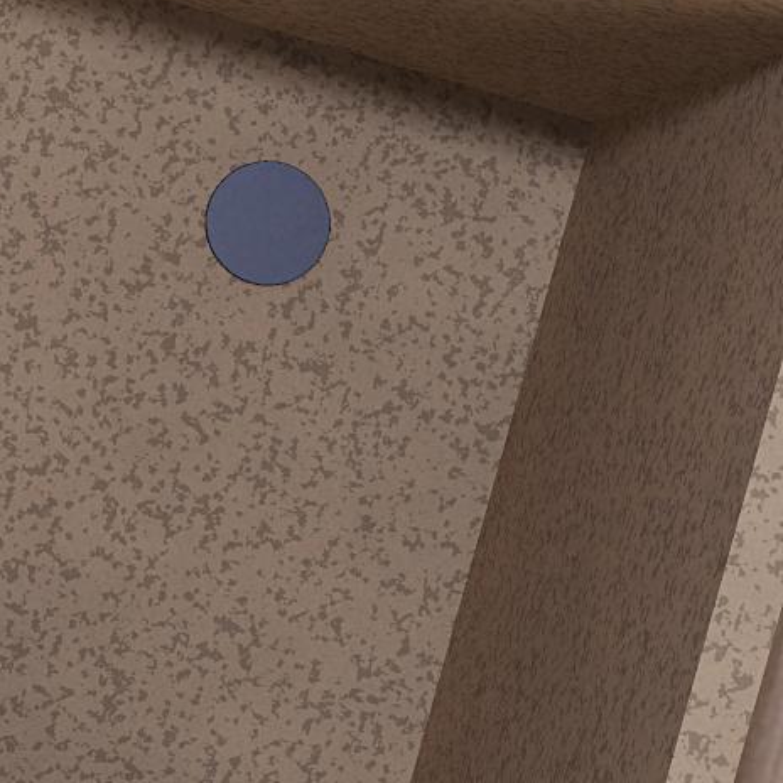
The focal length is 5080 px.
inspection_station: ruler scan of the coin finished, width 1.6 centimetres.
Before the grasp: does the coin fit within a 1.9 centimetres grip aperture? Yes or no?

yes

